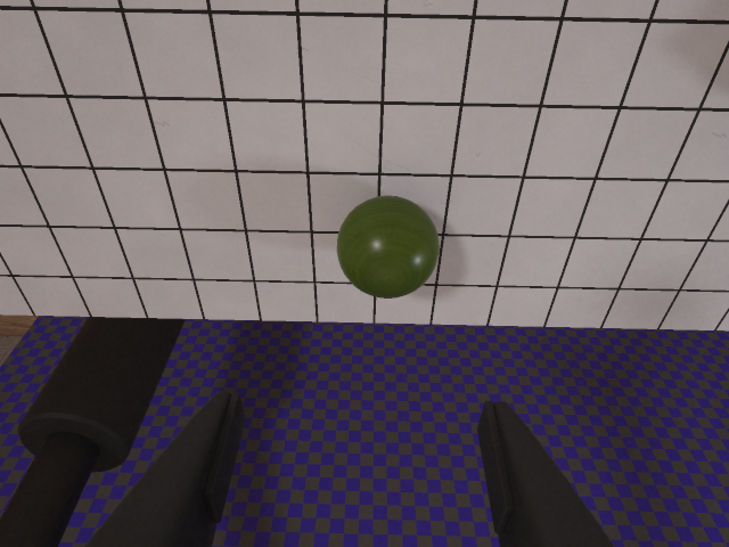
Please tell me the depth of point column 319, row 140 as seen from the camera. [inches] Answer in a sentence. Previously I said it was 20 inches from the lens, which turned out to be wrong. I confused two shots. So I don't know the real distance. That's 10.5 inches.
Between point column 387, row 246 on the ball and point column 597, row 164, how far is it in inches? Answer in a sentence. It comes to 5 inches.
